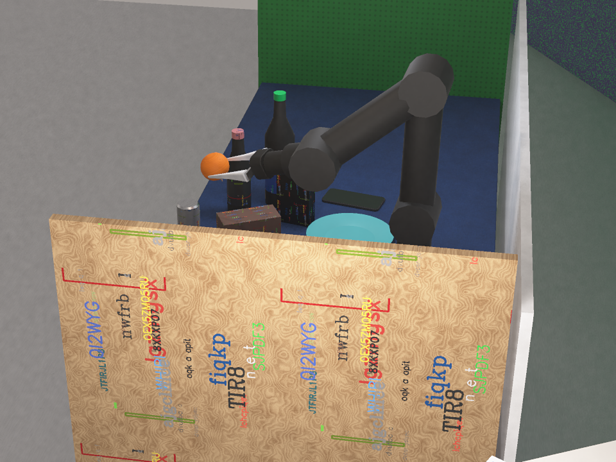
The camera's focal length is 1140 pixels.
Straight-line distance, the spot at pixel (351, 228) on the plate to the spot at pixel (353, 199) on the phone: 0.15 m.
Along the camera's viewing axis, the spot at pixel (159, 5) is 7.31 m out.
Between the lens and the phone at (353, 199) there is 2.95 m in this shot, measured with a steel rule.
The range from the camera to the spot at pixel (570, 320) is 4.12 m.
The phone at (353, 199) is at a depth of 2.95 m.
